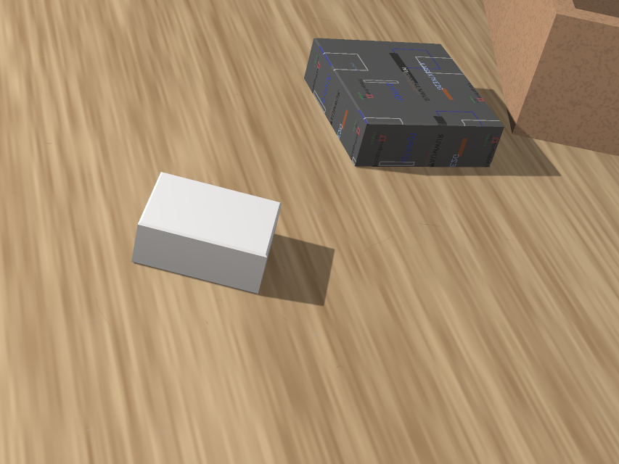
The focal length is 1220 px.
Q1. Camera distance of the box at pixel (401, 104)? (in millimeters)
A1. The depth is 621mm.

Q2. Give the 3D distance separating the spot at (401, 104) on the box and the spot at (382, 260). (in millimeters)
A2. ~104mm

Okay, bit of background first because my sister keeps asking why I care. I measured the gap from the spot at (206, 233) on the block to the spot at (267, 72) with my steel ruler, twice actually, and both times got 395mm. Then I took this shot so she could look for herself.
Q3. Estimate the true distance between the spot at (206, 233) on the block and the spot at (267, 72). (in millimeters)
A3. 395mm

